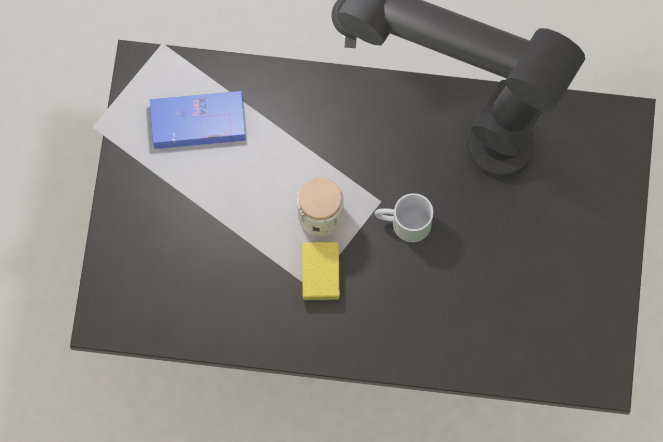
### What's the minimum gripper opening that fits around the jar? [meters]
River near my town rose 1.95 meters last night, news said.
around 0.09 meters

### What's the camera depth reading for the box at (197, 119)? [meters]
around 4 meters

